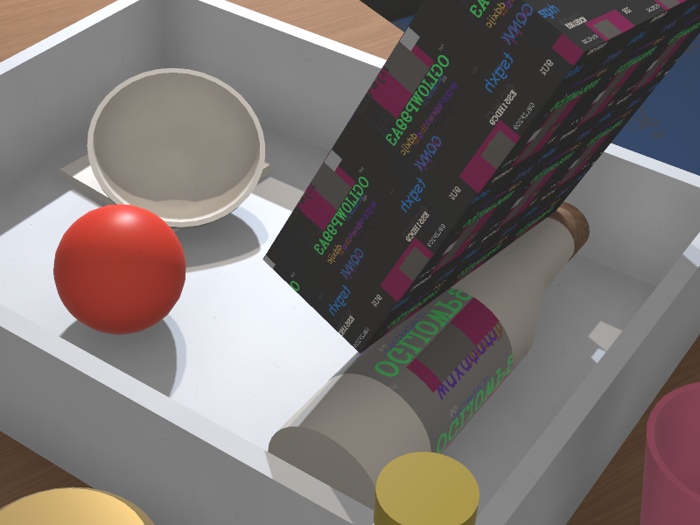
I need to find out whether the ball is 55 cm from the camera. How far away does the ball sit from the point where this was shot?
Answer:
Around 60.8 cm
